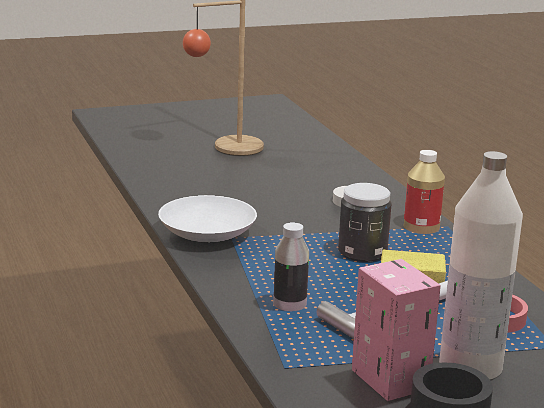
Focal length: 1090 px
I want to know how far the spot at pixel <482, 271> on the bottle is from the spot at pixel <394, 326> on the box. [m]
about 0.14 m
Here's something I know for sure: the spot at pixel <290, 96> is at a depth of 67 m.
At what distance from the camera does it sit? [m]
It looks closer to 5.09 m, so I'd double-check that 67 m.
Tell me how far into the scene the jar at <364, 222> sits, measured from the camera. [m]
about 1.79 m
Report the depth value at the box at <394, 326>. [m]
about 1.38 m
